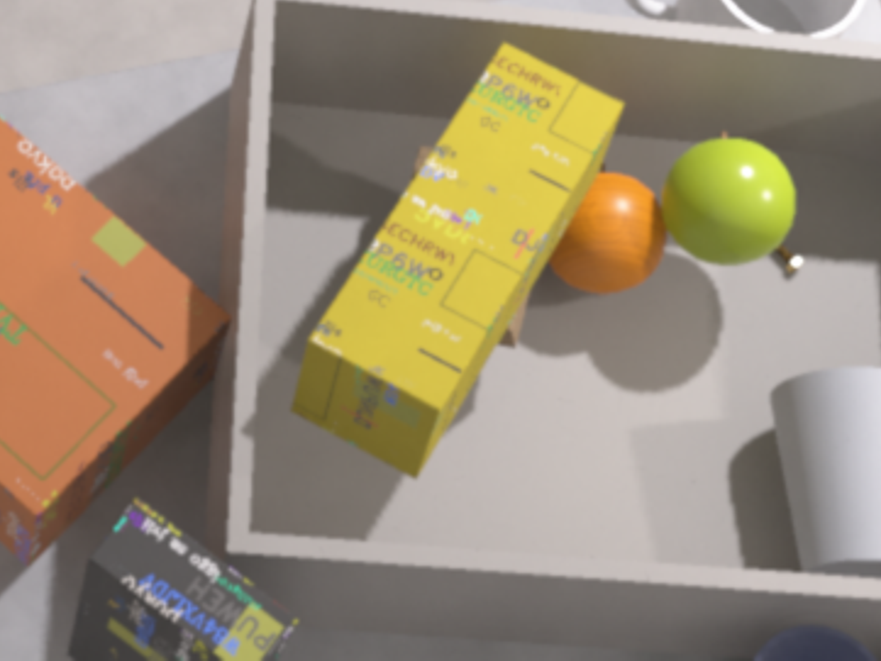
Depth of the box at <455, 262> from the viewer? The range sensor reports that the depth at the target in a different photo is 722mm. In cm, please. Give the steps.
Physical span ≈ 21.9 cm
Edges: (344, 440), (562, 73)
Apparent span = √((562 − 344)² + (440 − 73)²) = 427 px
Focal length ≈ 2500 px
Depth = focal length × physical span ÷ apparent span = 2500 × 21.9 ÷ 427 = 128.2 cm
